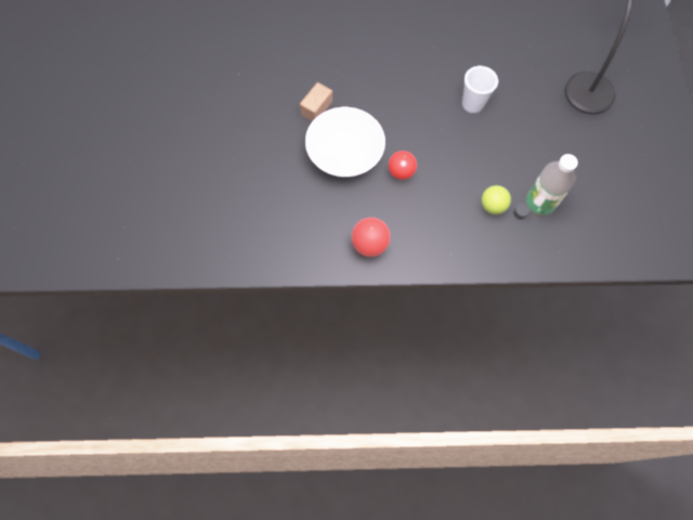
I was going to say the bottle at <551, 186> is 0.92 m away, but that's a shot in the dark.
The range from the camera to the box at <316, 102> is 1.37 m.
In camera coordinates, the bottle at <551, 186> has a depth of 1.21 m.
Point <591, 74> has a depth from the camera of 1.44 m.
